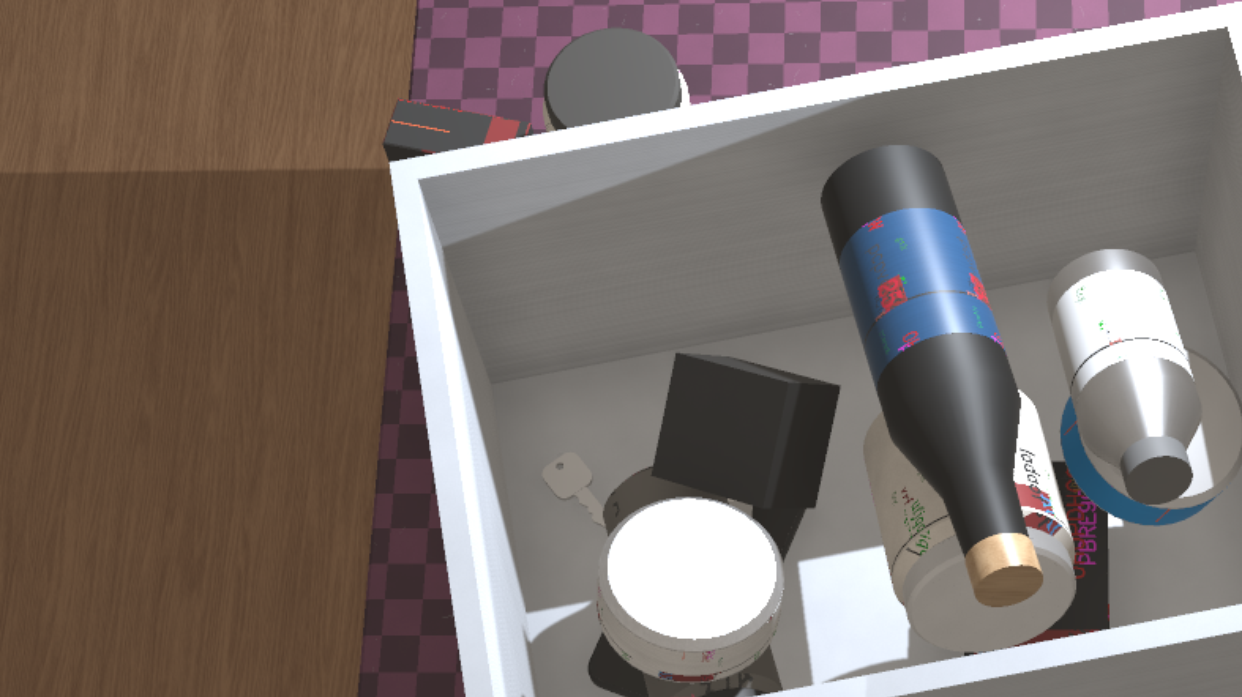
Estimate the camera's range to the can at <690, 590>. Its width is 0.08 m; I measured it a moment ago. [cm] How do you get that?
Real size = 8.0 cm, as given
Edge pixels: (597, 589), (781, 589)
Apparent size = 781 - 597 = 184 px
Focal length ~ 2900 px
Distance = focal length * real size / apparent size = 2900 * 8.0 / 184 = 126.1 cm
